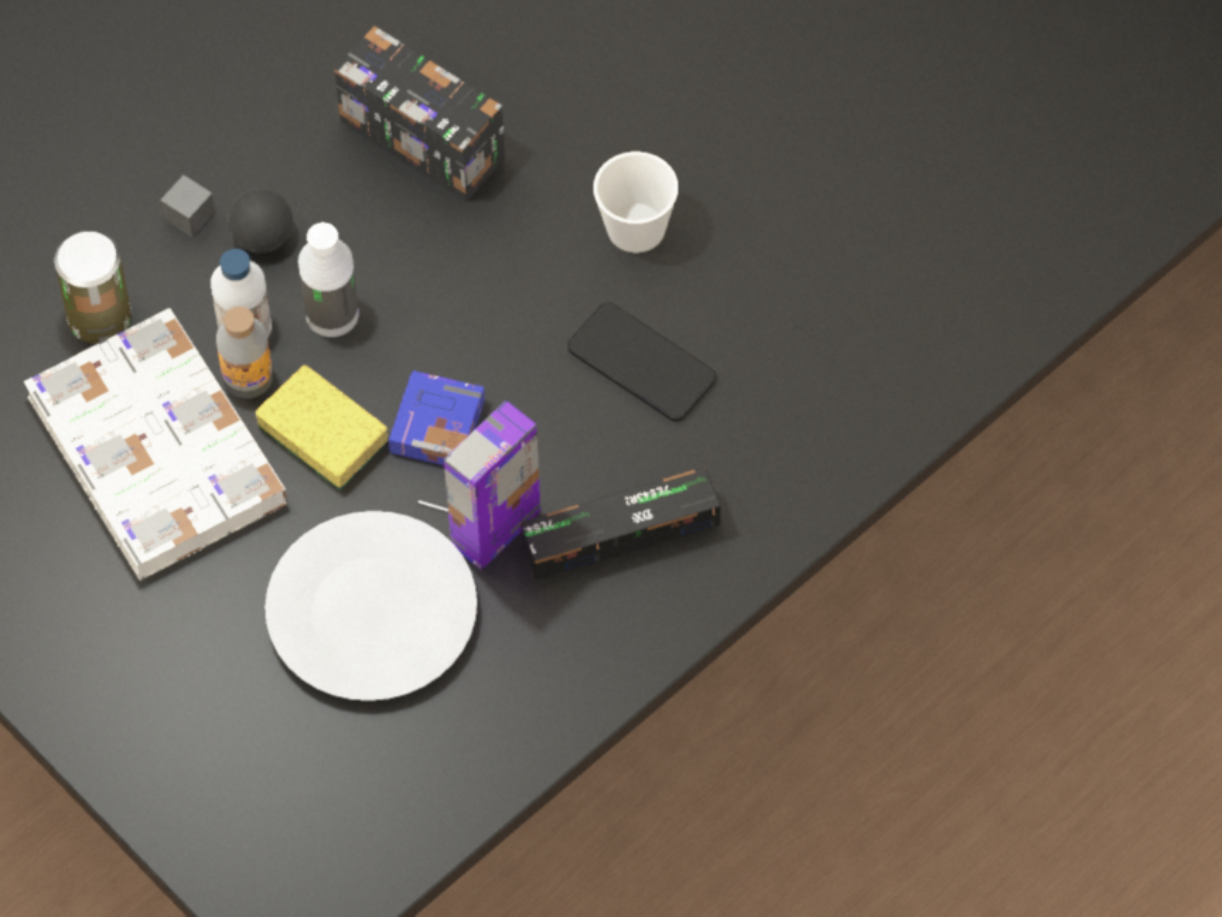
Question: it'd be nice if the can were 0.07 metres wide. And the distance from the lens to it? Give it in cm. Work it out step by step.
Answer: Real span ≈ 6.5 cm
Edges: (60, 293), (124, 280)
Span in the image = √((124 - 60)² + (293 - 280)²) = 65 px
Focal length ≈ 4560 px
Depth = focal length × real span / span in the image = 4560 × 6.5 / 65 = 456.0 cm
